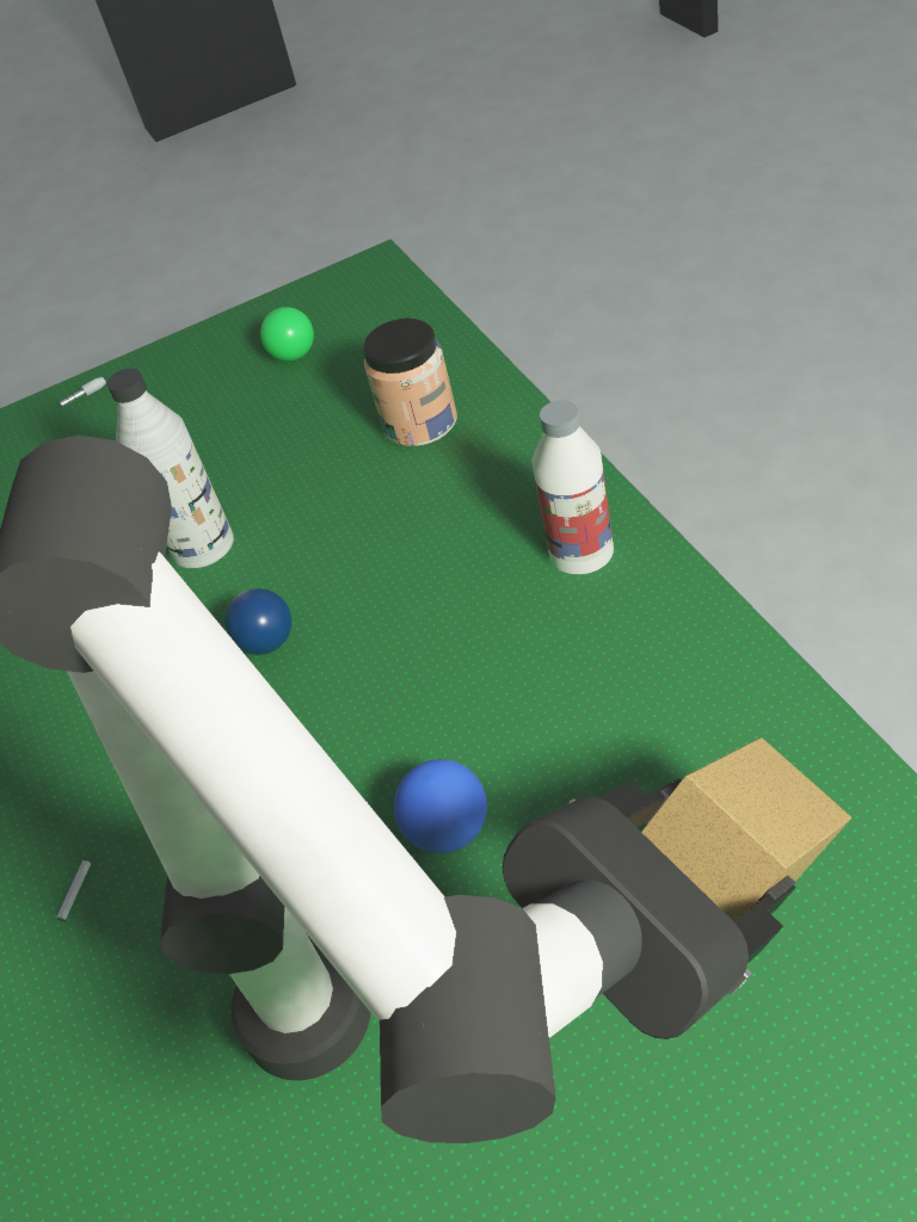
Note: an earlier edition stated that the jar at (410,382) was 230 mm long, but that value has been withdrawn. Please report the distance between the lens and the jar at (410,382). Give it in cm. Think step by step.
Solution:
Physical size: about 12.0 cm
Endpoints: (393, 320), (424, 444)
Size in pixels = sqrt((424 - 393)^2 + (444 - 320)^2) = 128 px
Focal length: about 1260 px
Distance = focal length * physical size / size in pixels = 1260 * 12.0 / 128 = 118.1 cm
